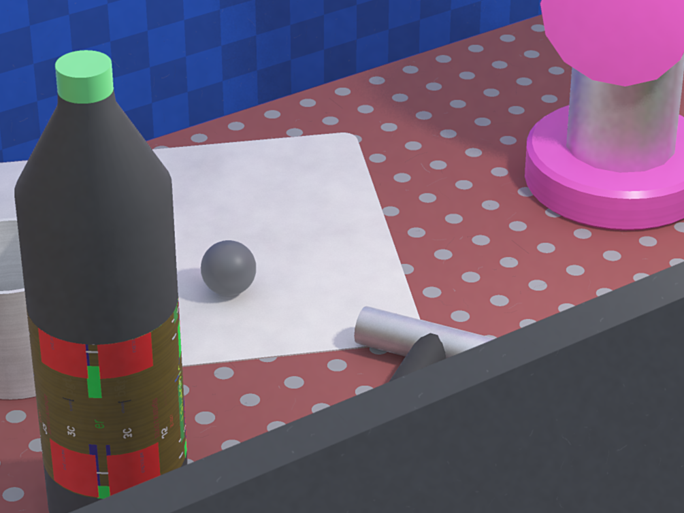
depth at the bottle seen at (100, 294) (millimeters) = 1100
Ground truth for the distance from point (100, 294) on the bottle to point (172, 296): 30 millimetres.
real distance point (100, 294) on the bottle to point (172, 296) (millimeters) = 30
